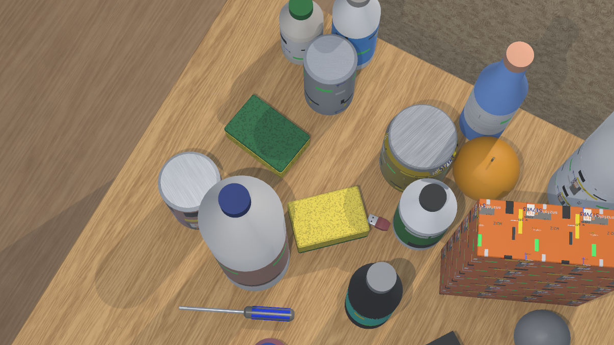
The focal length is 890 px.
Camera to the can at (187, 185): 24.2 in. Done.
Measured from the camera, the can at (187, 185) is 24.2 in away.
